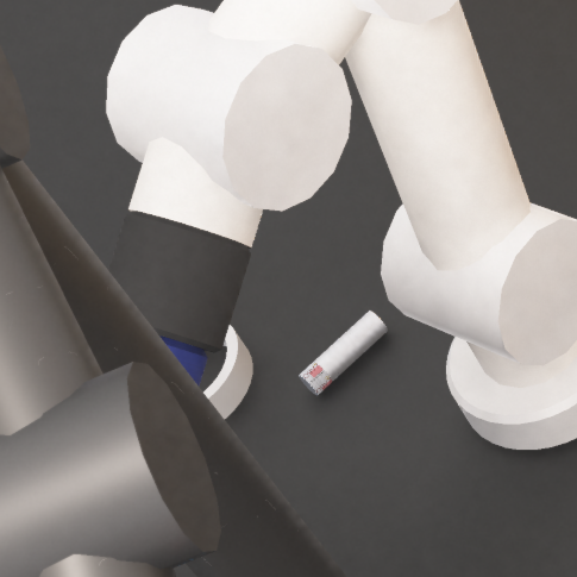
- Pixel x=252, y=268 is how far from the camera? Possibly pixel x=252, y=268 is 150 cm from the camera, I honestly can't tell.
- About 169.3 cm.
